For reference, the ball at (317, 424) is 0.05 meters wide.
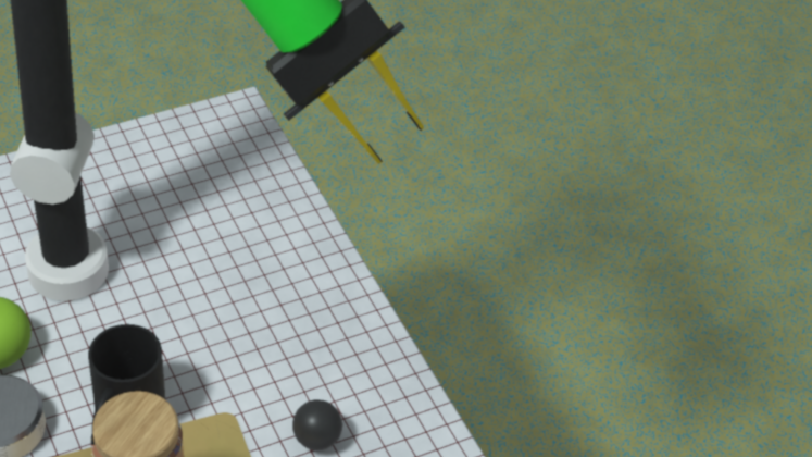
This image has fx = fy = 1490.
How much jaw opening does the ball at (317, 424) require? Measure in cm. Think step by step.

True span = 5.0 cm (as stated)
Answer: 5.0 cm
